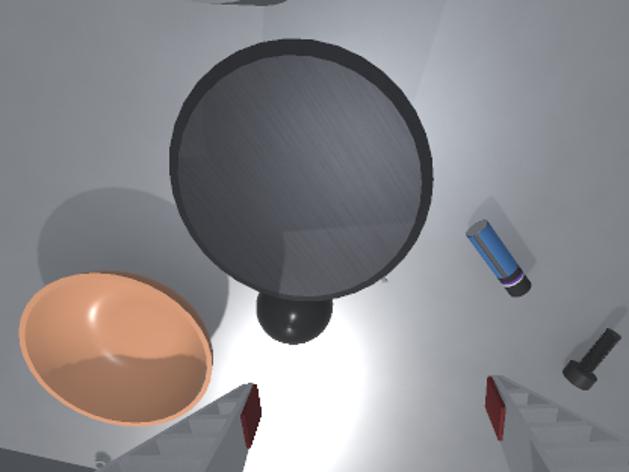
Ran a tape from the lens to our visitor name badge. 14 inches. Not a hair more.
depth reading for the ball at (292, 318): 8 inches
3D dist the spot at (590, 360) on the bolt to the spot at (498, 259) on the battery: 4 inches
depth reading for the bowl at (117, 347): 11 inches
